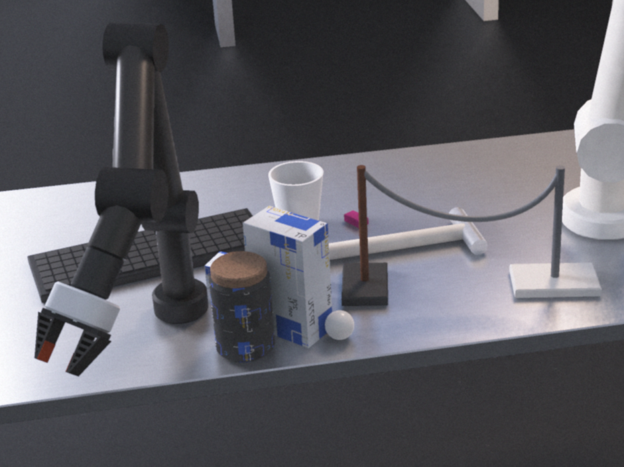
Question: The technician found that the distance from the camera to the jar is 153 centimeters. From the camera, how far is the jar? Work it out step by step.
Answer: Depth ≈ 153.0 cm (given)
So the depth is 153.0 cm.
